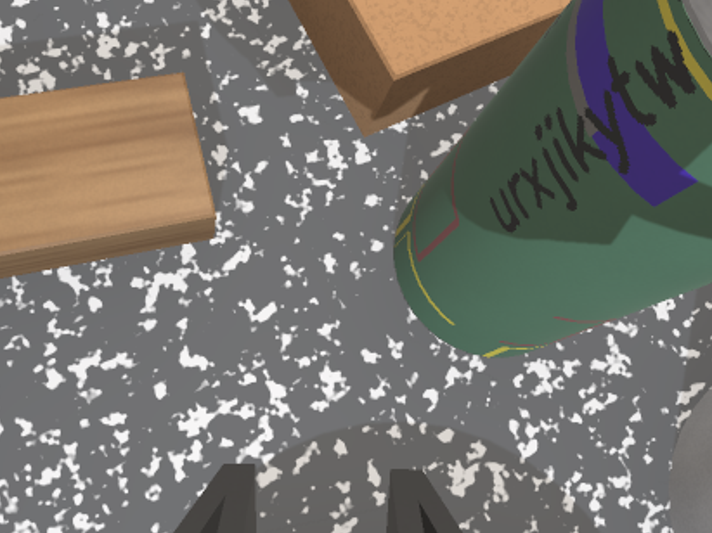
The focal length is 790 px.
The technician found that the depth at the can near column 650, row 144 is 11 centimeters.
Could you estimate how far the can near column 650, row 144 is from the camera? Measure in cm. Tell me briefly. That's given as 11 centimeters.
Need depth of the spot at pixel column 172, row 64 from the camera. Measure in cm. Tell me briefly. The camera is 22.9 centimeters from the spot at pixel column 172, row 64.
